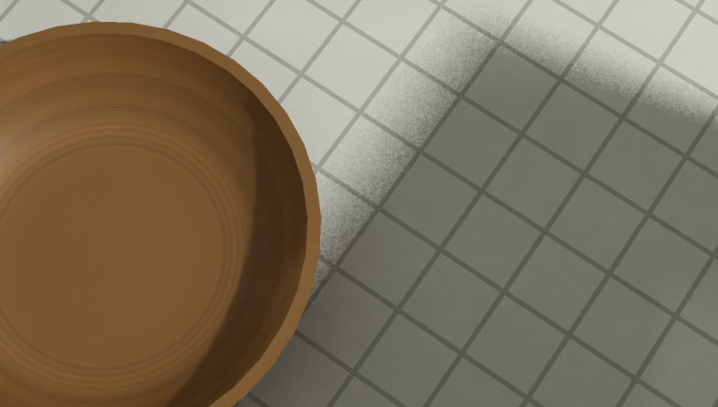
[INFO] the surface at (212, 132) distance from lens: 28 cm
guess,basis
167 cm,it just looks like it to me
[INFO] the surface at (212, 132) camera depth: 28 cm
